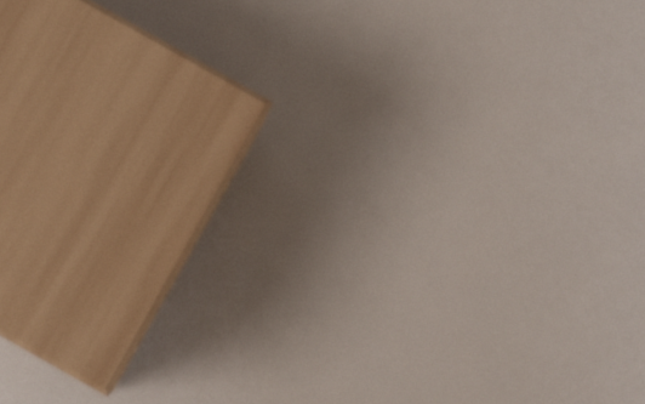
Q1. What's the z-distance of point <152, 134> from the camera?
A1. 9.6 inches from the camera.

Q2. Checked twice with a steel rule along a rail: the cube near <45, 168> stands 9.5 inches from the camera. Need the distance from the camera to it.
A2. It's 9.5 inches away.

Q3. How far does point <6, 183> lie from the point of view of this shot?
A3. It's 9.5 inches away.

